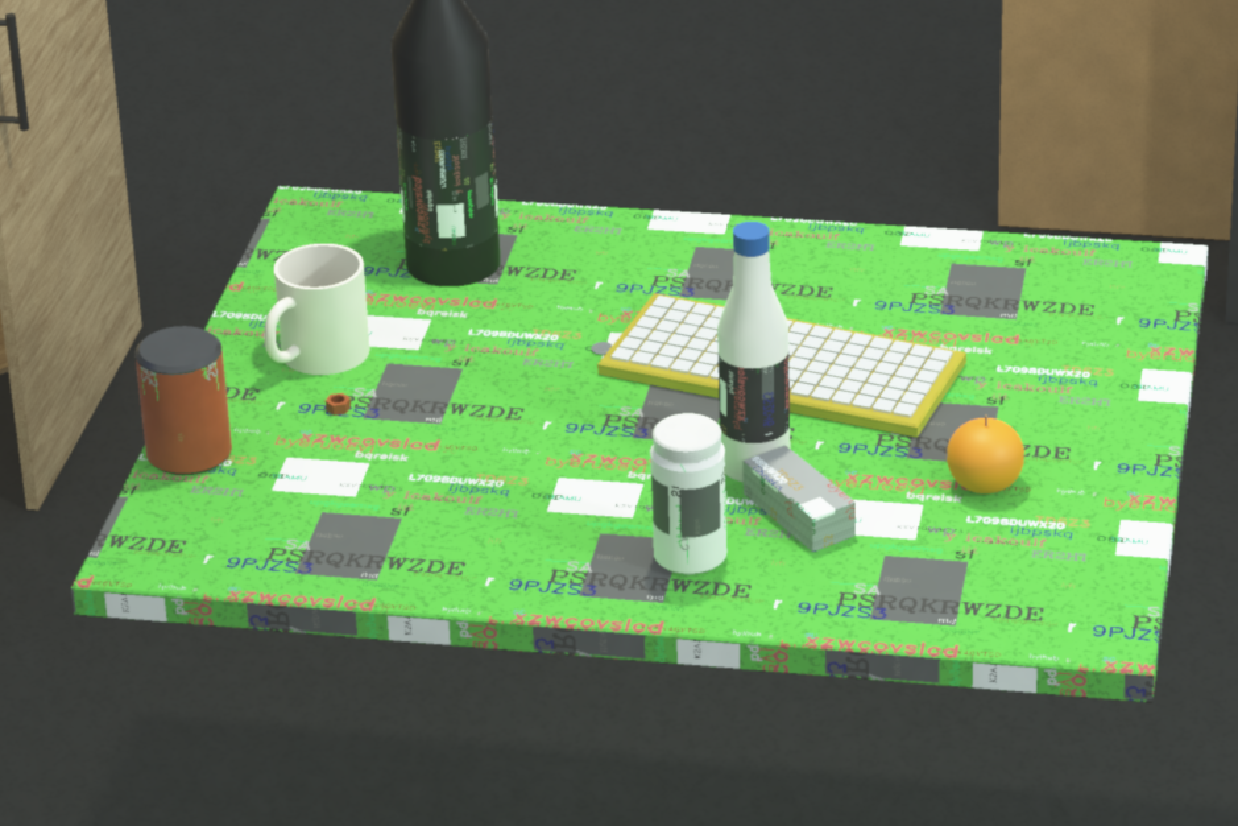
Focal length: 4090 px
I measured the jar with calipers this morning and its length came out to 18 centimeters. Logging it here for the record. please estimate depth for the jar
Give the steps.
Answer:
Physical size = 18.0 cm (your figure)
Endpoints: (686, 414), (690, 574)
Size in pixels = √((690 - 686)² + (574 - 414)²) = 160 px
Distance from the camera = focal length · physical size / size in pixels = 4090 · 18.0 / 160 = 460.1 cm
